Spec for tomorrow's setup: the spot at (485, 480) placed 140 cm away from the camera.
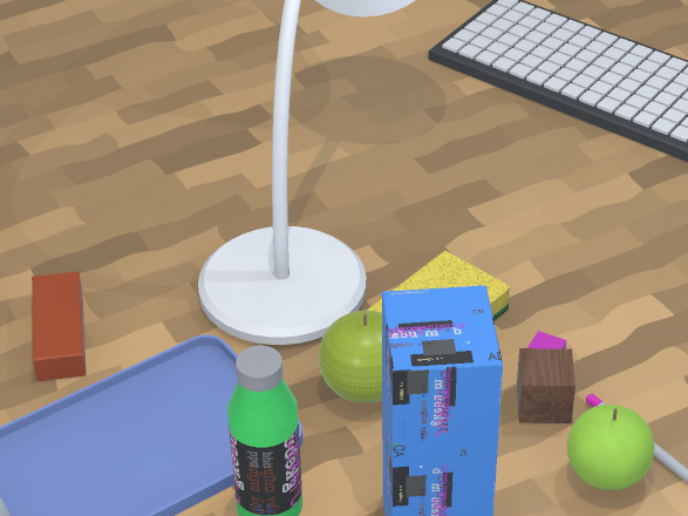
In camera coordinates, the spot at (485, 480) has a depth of 103.9 cm.
